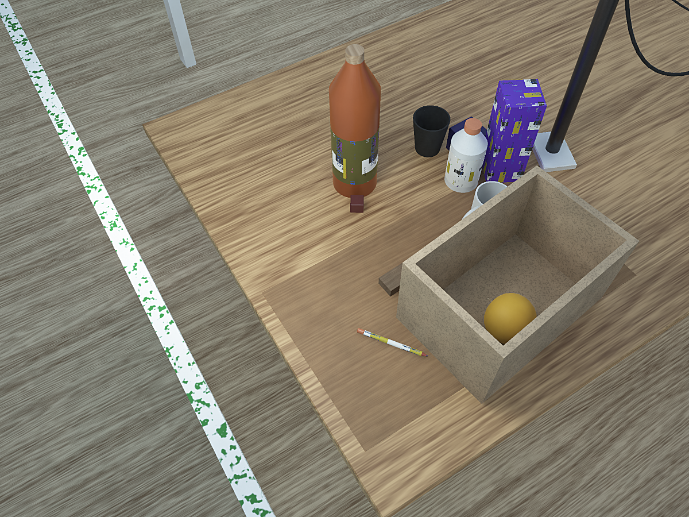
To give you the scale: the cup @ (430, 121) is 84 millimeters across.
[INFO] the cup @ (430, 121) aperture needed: 84 millimeters.
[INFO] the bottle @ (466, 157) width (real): 87 millimeters.
